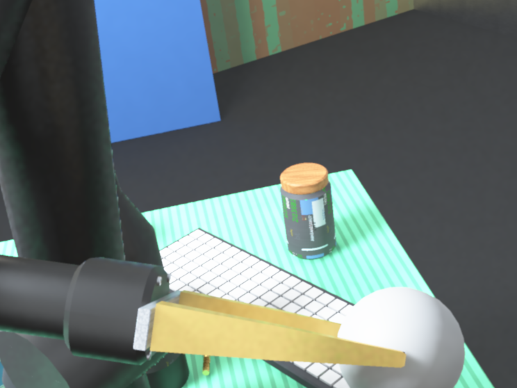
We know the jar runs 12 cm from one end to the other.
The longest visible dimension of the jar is 12 cm.
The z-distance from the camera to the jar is 91 cm.
